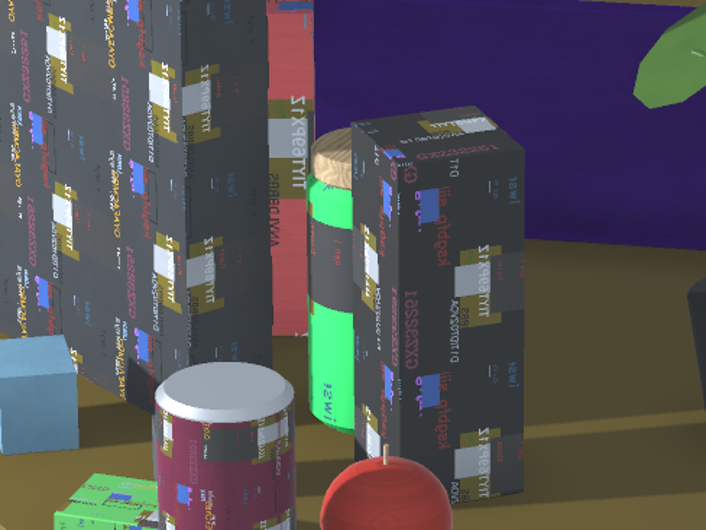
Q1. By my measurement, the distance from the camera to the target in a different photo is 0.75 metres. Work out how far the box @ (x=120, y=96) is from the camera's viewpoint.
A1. 2.43 metres

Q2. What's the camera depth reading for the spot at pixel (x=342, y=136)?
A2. 2.44 metres

